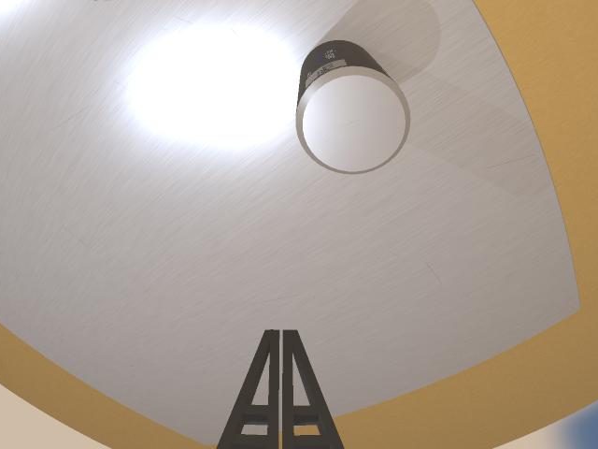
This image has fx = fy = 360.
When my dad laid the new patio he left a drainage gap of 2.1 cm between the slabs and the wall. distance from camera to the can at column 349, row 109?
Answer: Close to 18.9 cm.
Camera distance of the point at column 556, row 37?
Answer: It's about 87.6 cm away.
